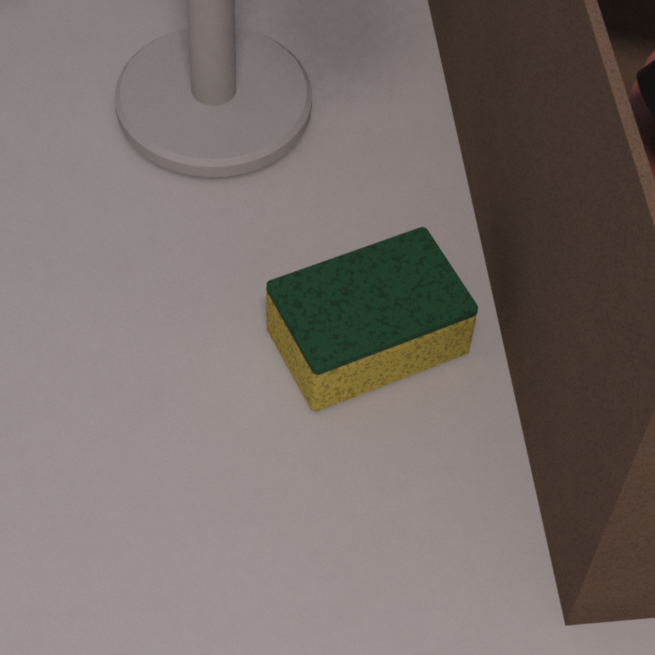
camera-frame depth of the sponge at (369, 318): 0.672 m
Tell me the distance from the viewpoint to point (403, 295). 0.68 m
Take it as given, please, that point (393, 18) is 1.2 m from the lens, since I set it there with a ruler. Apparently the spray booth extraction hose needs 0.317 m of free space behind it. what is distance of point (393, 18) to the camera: 1.2 m
